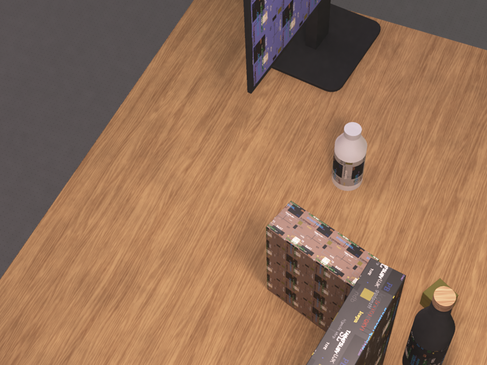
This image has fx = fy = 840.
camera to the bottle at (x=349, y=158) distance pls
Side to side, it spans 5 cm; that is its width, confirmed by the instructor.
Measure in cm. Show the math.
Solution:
Physical span ≈ 5.0 cm (given)
Edges: (334, 154), (365, 158)
Apparent span = √((365 − 334)² + (158 − 154)²) = 31 px
Depth = focal length × physical span ÷ apparent span = 840 × 5.0 ÷ 31 = 135.5 cm
